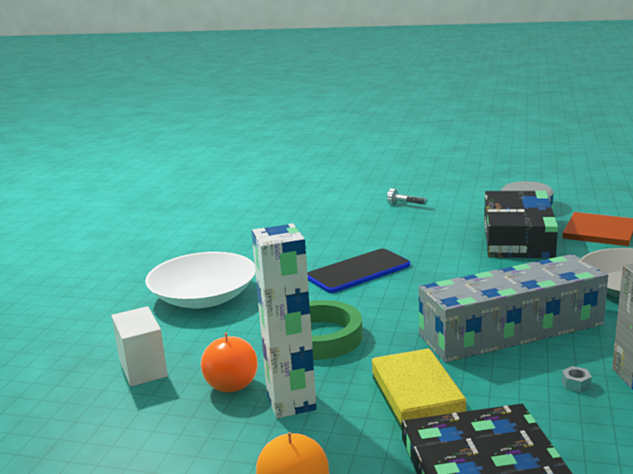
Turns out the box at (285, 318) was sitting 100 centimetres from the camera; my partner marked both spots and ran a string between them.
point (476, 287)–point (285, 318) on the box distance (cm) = 34.3
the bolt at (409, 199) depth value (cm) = 178.1
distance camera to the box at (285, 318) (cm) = 100
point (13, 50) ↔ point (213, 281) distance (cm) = 395.9
